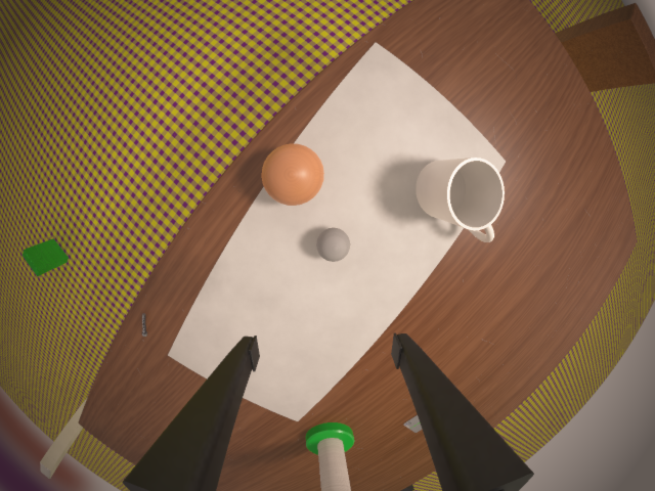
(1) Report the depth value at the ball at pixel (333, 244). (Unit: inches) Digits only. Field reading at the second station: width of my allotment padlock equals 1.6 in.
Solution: 12
